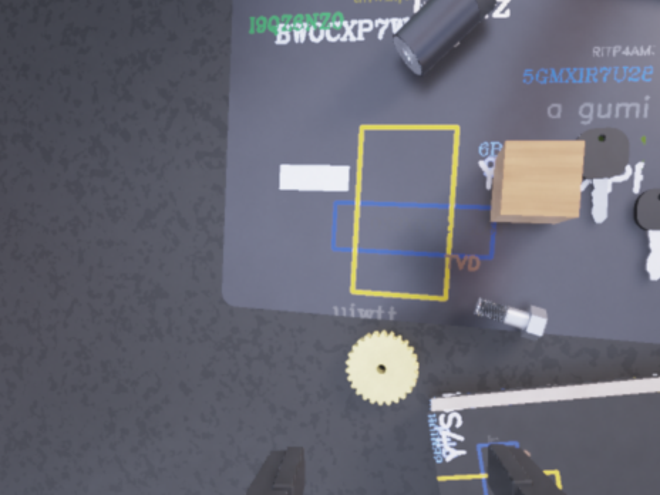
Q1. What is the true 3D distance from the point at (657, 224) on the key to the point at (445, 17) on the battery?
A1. Approx. 6 in

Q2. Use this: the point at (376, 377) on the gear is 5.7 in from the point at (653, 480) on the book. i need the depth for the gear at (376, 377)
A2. Approx. 8.4 in

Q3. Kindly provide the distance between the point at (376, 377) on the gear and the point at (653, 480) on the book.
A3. 5.7 in

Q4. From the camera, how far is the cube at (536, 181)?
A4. Approx. 6.6 in

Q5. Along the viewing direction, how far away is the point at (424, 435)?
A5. Approx. 8.3 in

